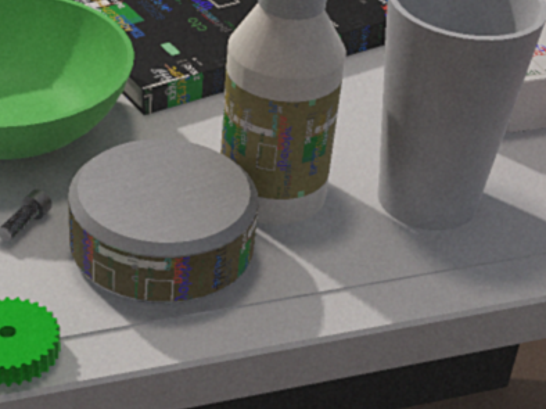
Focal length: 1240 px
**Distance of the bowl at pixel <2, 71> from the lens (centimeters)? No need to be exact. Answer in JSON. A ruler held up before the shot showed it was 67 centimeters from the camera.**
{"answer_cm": 67}

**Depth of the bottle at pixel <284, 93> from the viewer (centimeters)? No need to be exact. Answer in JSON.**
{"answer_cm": 55}

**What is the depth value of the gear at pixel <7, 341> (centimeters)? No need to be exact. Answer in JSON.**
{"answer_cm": 50}

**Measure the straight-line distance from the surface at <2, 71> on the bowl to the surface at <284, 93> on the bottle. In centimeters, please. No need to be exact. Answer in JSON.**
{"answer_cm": 19}

